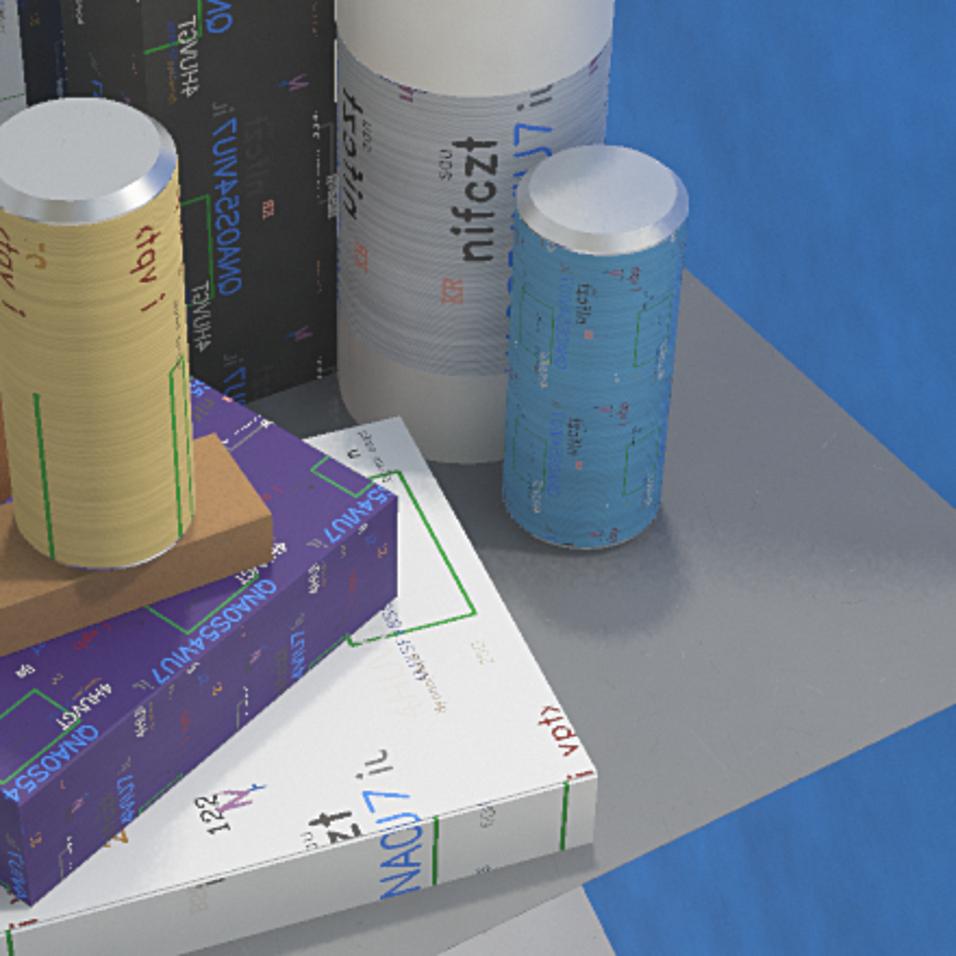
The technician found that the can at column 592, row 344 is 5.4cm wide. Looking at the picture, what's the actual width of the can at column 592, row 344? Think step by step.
Actual span = 5.4 cm, as given
No estimate is needed, so the answer is 5.4 cm.
